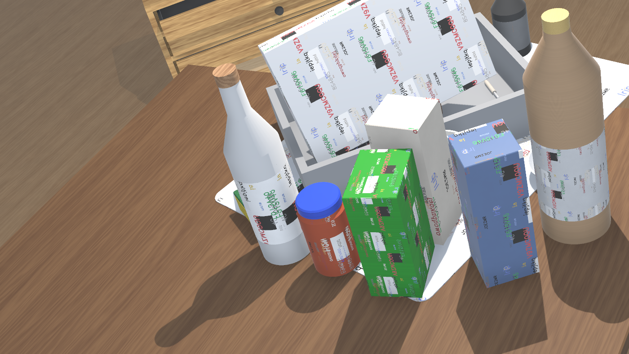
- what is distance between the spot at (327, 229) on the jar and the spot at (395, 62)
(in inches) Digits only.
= 11.3
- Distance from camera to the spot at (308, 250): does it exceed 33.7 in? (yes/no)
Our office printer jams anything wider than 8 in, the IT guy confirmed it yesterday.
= Yes
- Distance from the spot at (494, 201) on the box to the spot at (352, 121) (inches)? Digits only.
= 12.7
